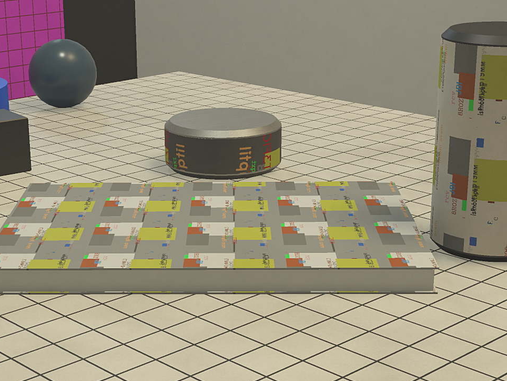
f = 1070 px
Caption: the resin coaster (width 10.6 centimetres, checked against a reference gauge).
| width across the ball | 6.1 centimetres. |
